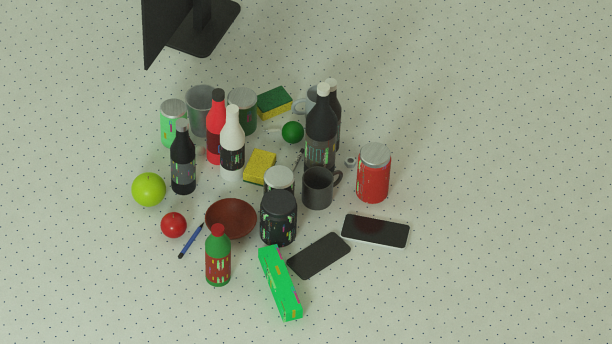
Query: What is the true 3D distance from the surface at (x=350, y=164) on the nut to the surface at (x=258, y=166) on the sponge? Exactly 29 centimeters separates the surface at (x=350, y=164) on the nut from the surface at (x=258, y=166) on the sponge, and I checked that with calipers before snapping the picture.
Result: 29 centimeters
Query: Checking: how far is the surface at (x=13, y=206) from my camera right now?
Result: 609 centimeters
